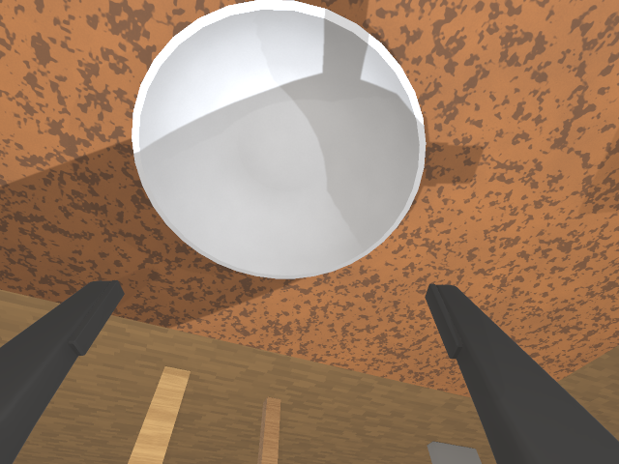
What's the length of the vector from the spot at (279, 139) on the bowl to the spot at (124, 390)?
2280 mm.

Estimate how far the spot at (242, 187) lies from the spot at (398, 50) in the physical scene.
118 mm.

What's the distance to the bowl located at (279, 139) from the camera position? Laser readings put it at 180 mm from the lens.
180 mm.

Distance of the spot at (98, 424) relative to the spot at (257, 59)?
2821 mm.

